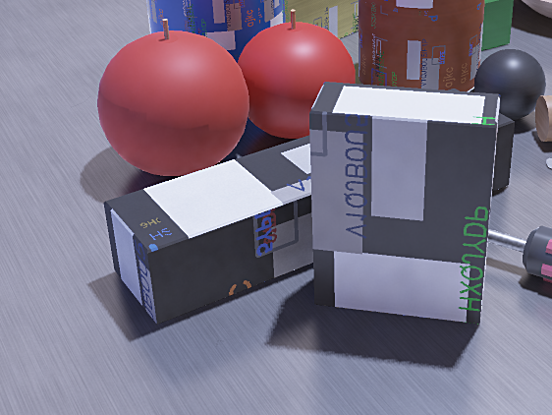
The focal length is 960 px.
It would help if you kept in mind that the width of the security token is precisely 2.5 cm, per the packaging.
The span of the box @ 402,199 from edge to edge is 6.9 cm.
